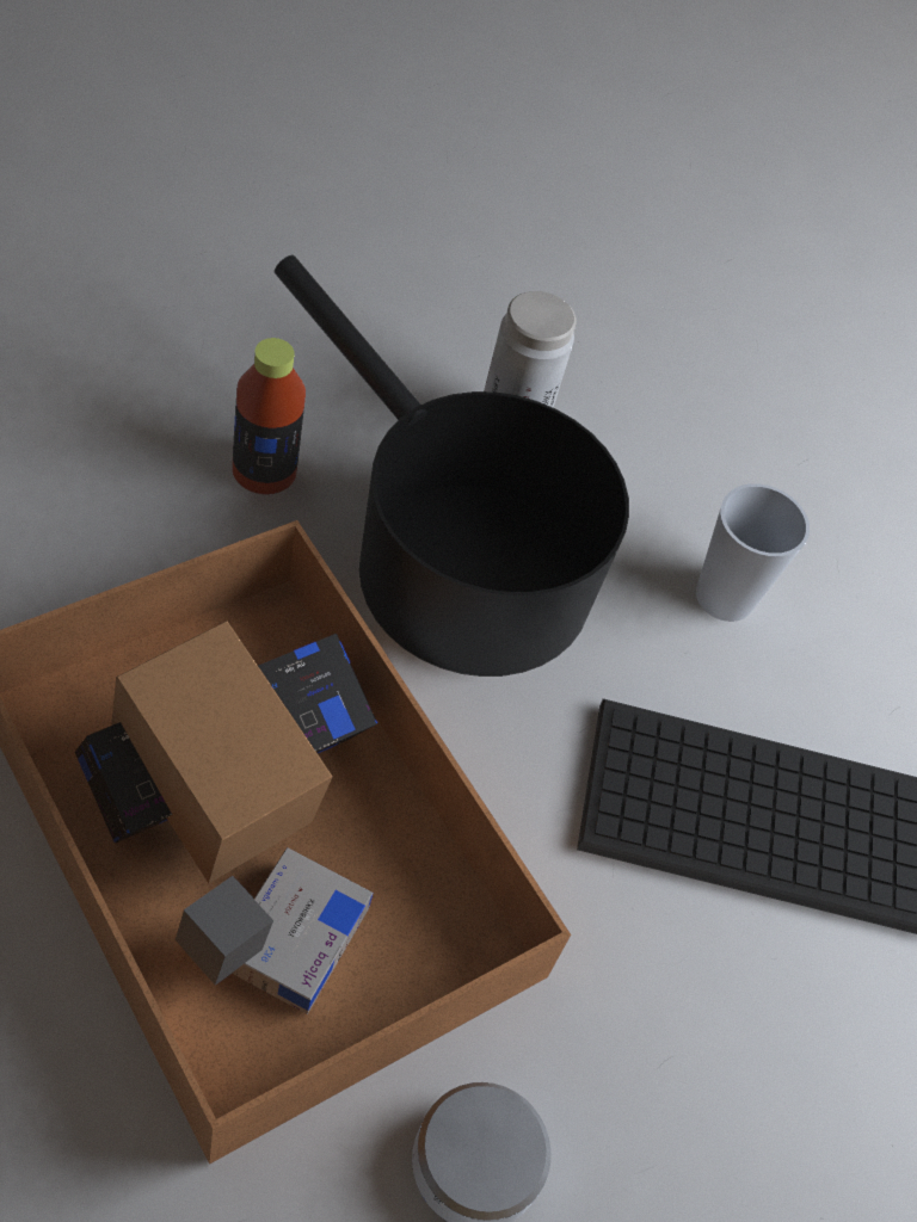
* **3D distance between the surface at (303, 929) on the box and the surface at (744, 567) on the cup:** 447 mm
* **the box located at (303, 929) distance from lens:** 1022 mm
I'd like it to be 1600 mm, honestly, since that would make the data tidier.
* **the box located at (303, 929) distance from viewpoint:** 1022 mm
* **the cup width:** 64 mm
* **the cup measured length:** 117 mm
